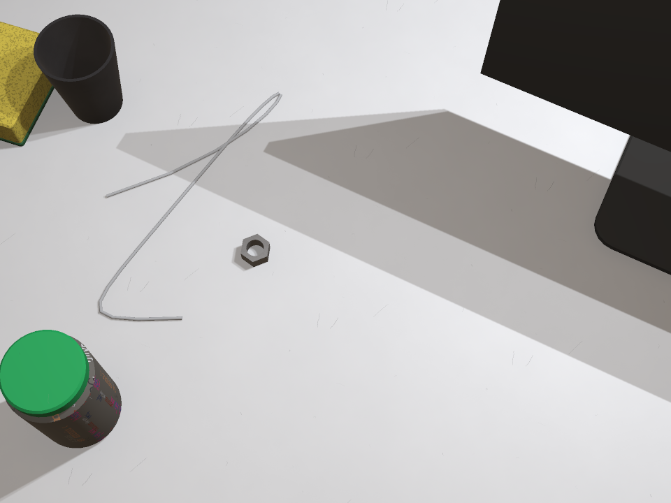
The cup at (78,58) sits 94 centimetres from the camera.
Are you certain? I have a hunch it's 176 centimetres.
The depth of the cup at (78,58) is 94 centimetres.
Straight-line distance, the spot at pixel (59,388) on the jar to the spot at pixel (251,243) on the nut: 25 centimetres.
